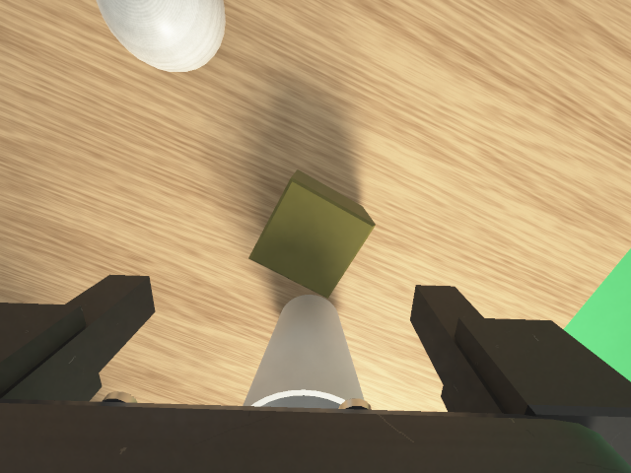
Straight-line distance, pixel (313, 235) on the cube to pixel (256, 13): 13.3 cm.
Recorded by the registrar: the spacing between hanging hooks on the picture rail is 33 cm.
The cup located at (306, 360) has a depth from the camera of 14.3 cm.
